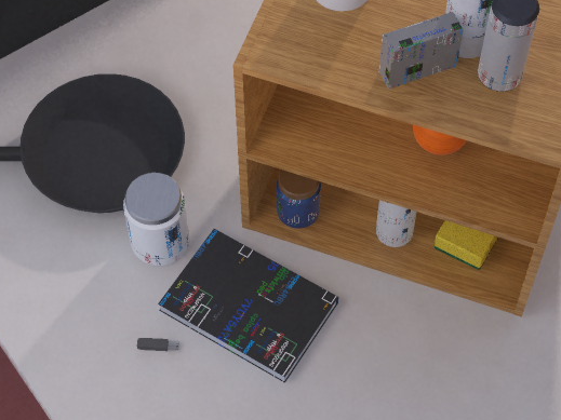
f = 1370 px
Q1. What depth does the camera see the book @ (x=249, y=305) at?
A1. Approximately 1.89 meters

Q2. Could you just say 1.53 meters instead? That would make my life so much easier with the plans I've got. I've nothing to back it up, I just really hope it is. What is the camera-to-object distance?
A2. Approximately 1.89 meters

